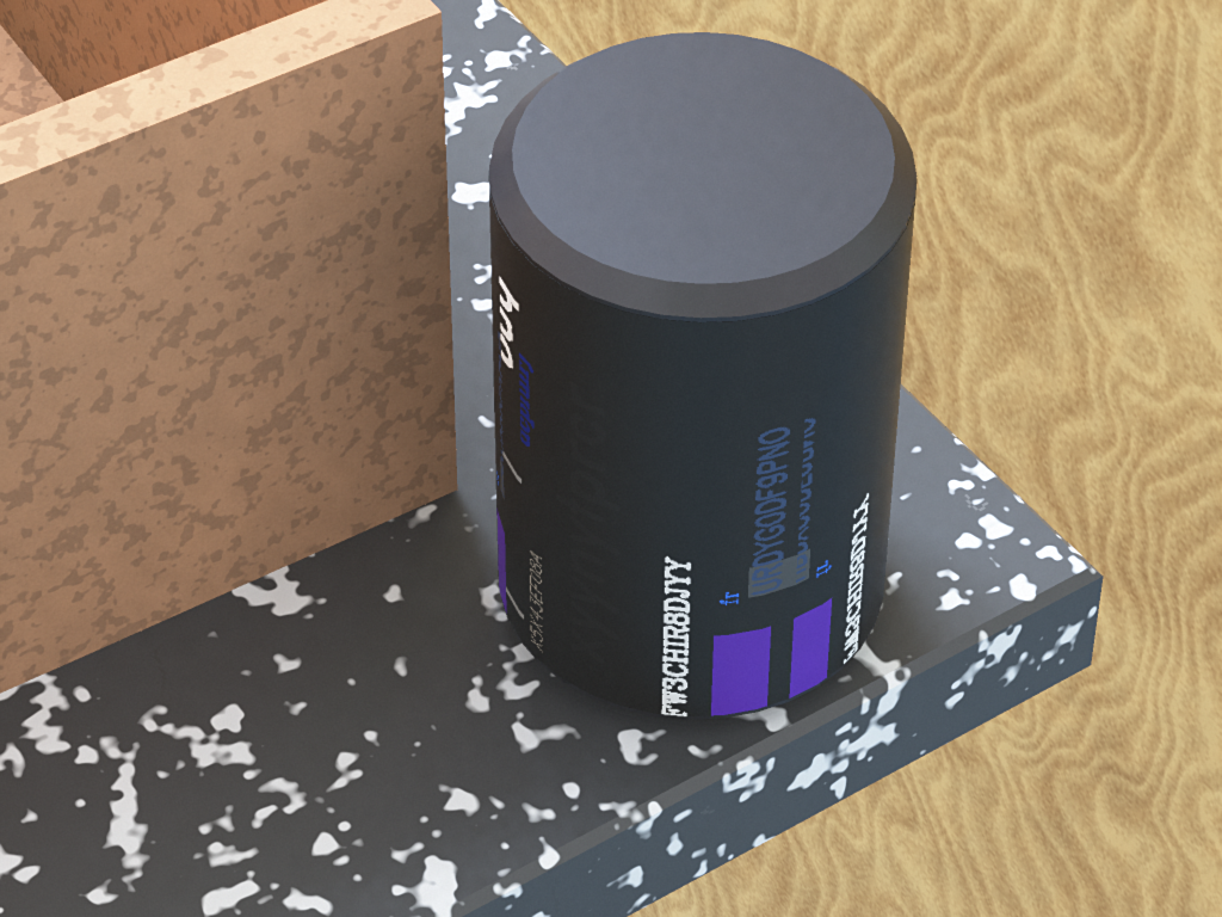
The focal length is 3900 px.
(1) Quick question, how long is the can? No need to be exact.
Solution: 13 cm.
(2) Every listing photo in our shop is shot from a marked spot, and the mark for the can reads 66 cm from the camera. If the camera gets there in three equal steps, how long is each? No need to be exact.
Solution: 22 cm.
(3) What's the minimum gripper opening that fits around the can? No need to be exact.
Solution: 7 cm.
